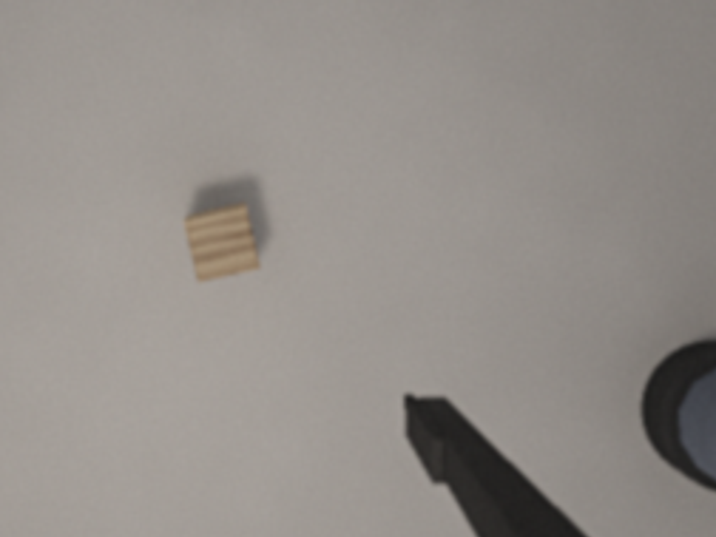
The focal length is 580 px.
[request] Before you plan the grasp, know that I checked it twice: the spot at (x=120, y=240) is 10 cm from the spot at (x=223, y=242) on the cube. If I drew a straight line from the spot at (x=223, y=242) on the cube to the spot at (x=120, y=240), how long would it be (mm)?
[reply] 100 millimetres.
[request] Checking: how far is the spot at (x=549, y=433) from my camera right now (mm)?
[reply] About 562 millimetres.
